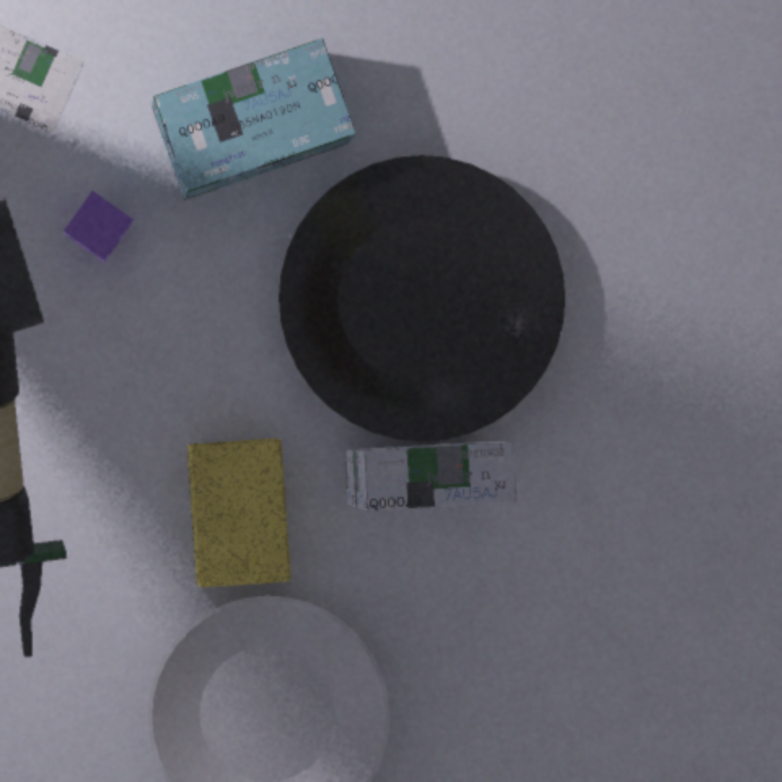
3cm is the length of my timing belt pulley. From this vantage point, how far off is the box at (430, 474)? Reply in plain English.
The box at (430, 474) has a depth from the camera of 189cm.
